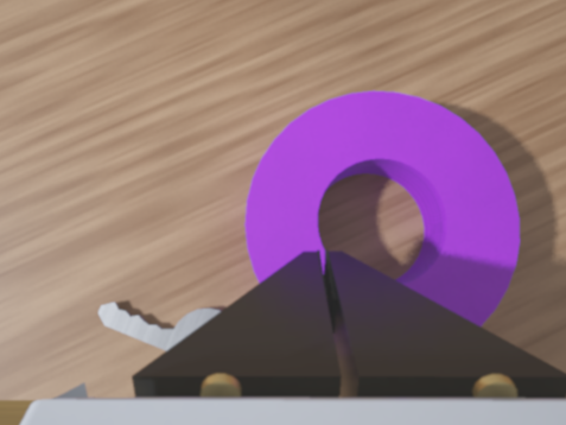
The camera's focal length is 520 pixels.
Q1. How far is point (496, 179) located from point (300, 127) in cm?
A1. About 5.1 cm.

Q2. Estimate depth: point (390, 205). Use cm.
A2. I'd say 14.9 cm.

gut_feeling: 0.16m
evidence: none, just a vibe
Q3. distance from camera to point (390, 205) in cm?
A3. Looks like 14.9 cm.

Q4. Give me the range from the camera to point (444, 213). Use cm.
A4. Roughly 13.1 cm from the viewpoint.

